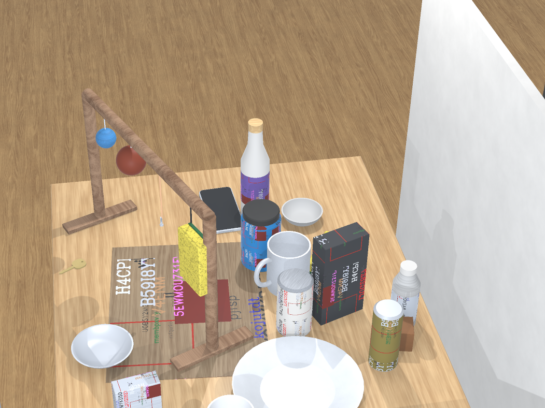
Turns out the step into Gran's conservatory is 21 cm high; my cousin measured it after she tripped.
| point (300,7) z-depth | 503 cm |
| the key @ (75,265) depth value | 210 cm |
